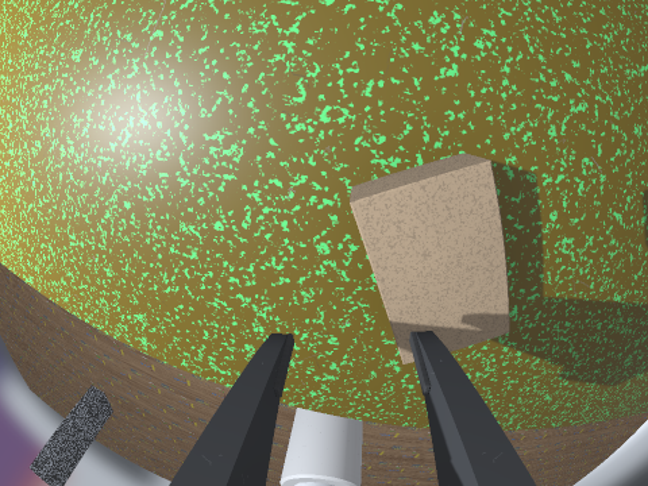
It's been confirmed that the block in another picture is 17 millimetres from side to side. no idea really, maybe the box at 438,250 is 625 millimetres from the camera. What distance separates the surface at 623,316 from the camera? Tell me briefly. Along the camera's viewing axis, the surface at 623,316 is 149 millimetres out.
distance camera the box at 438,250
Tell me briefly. Relative to the camera, the box at 438,250 sits at a depth of 114 millimetres.
